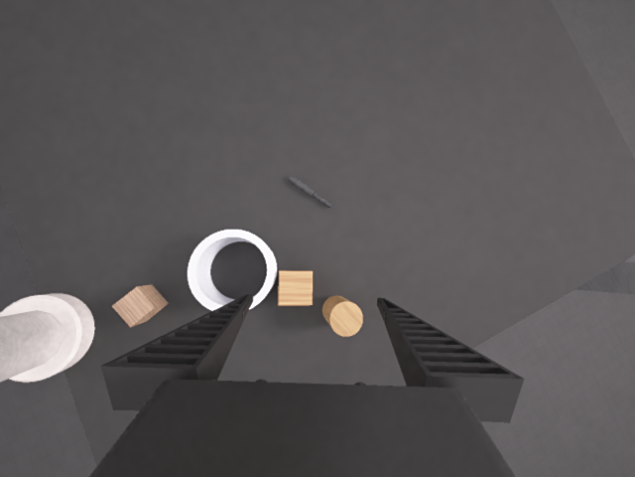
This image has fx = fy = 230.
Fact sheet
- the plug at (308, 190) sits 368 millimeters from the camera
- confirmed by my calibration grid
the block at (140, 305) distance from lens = 296 millimeters.
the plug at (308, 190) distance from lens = 368 millimeters.
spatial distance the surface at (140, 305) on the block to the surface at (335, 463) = 328 millimeters.
